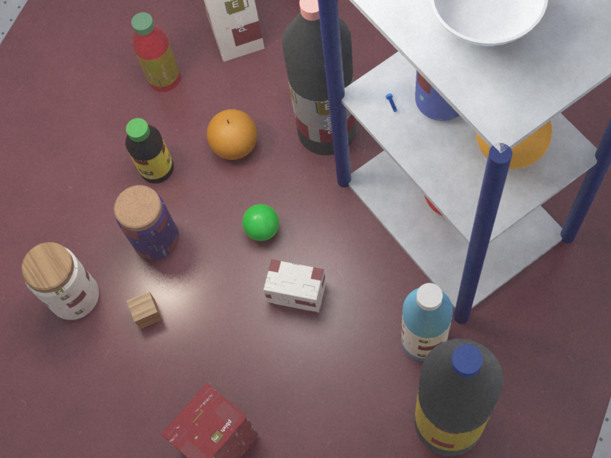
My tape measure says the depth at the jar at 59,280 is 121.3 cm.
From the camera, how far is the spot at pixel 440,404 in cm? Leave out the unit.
99.7
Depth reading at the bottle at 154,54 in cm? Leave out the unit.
136.6
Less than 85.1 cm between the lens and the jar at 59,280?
No
